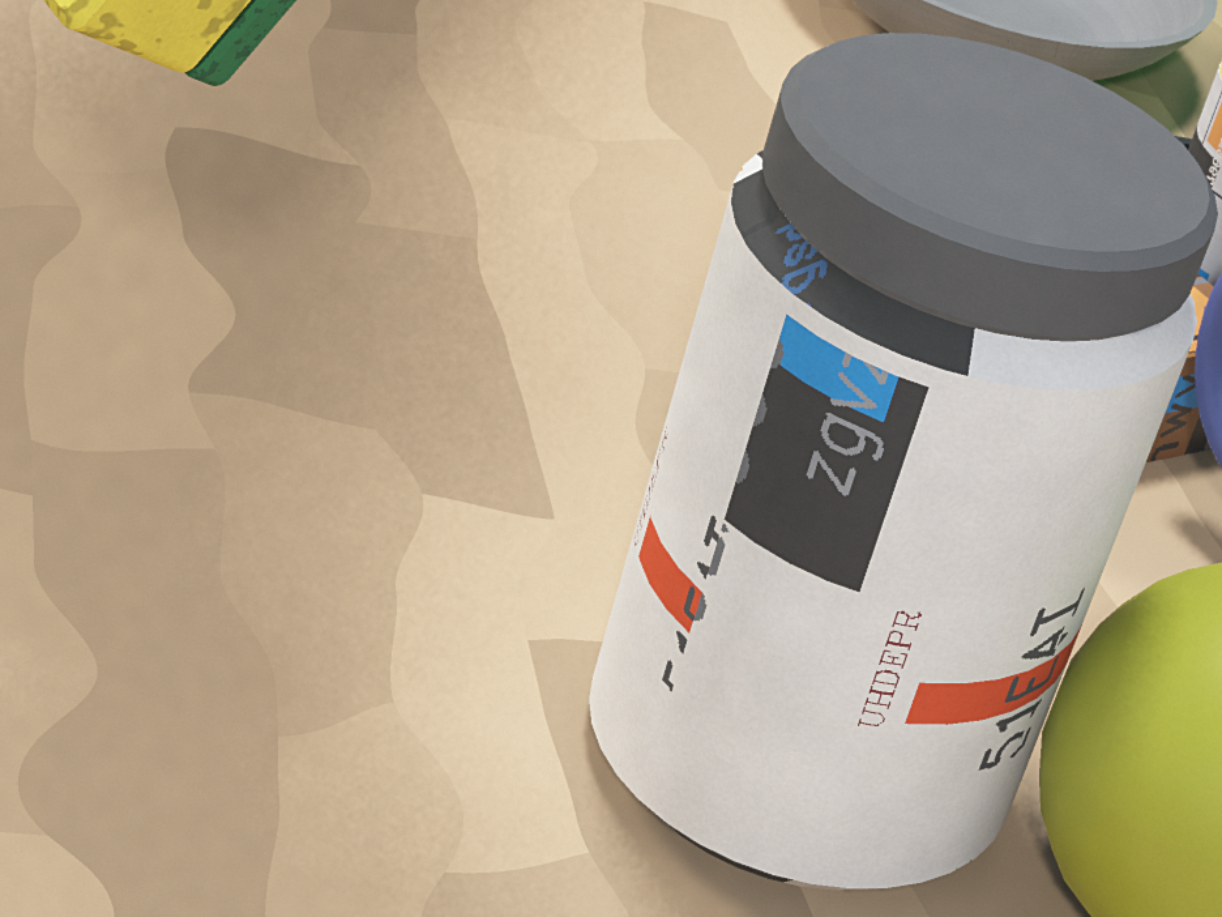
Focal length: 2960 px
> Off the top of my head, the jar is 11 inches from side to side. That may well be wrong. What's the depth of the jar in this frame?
Somewhere near 16.6 inches.
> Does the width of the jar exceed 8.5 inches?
No
